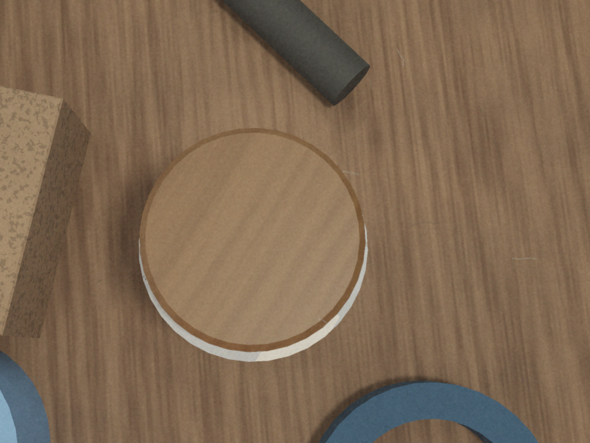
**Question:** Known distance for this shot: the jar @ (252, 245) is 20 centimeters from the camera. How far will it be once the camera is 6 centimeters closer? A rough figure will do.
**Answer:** 14 centimeters.

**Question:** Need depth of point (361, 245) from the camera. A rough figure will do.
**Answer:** Around 20 centimeters.

